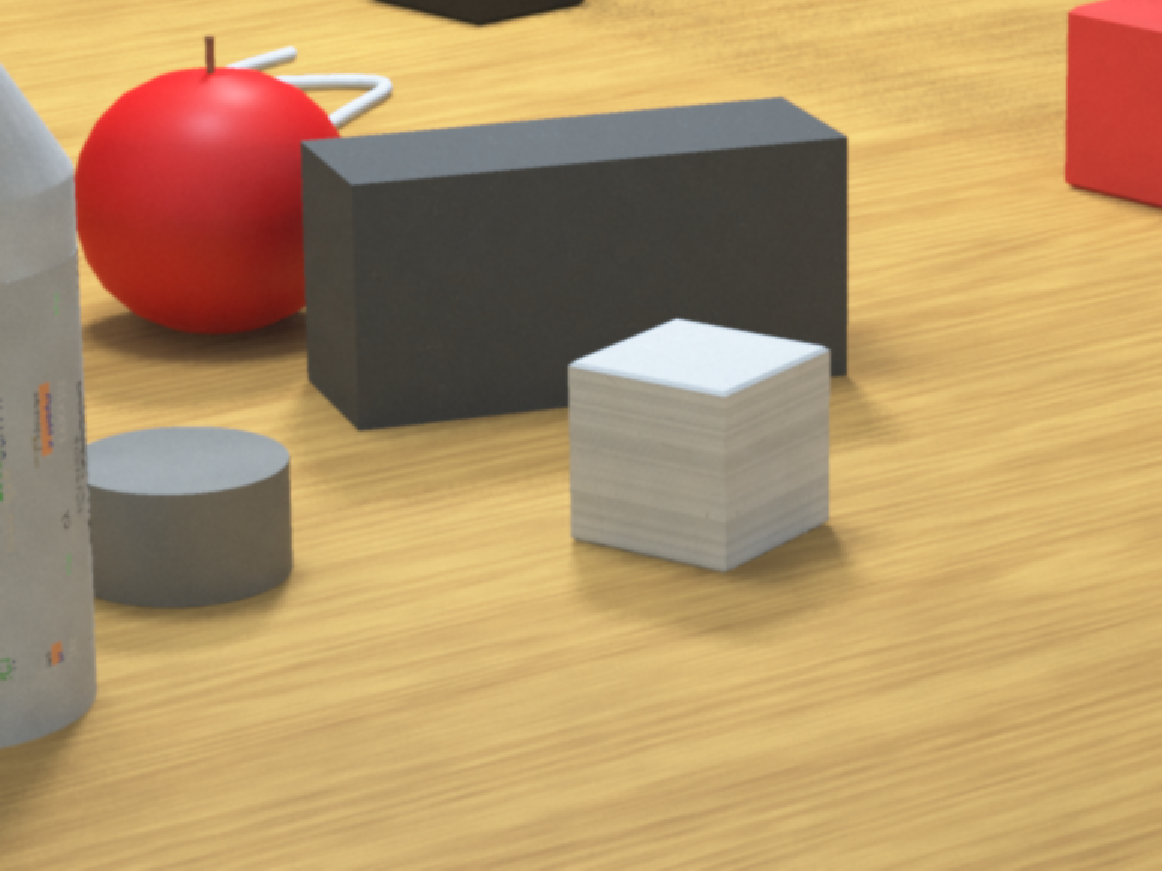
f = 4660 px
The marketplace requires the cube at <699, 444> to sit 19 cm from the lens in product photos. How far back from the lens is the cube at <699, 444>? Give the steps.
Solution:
Physical span ~ 6.2 cm
Edge pixels: (570, 445), (828, 445)
Apparent span = 828 - 570 = 258 px
Distance = focal length * physical span / apparent span = 4660 * 6.2 / 258 = 112.0 cm
